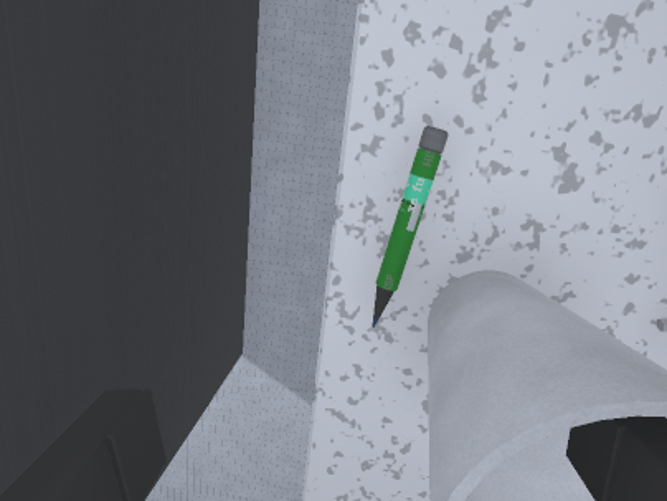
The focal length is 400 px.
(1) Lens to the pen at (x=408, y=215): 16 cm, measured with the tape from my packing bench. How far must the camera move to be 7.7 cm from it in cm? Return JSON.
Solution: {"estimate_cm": 8.3}
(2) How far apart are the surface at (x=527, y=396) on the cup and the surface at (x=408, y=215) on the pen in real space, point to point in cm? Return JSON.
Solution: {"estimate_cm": 9.4}
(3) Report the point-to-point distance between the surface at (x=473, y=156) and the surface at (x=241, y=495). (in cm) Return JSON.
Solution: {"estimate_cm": 159.6}
